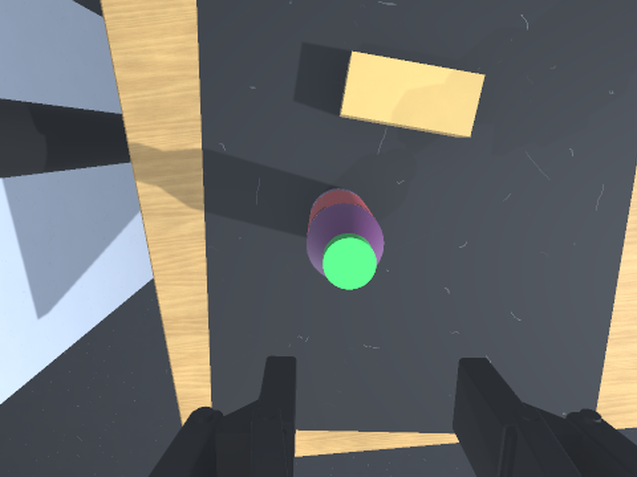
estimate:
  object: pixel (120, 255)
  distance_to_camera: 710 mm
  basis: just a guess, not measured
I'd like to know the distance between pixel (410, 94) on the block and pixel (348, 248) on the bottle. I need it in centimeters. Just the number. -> 16.1
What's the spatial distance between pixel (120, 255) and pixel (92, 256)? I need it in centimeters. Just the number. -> 12.5
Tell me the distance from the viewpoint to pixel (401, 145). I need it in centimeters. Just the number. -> 39.6
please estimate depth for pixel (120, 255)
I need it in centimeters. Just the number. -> 107.4
